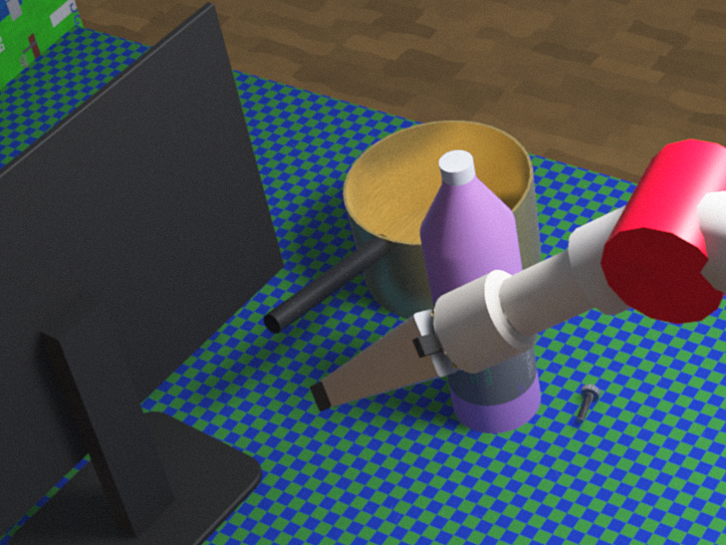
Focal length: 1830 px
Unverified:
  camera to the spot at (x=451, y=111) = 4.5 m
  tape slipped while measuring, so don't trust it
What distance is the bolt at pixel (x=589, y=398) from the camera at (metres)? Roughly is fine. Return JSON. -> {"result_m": 1.8}
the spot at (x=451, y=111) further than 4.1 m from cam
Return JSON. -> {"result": false}
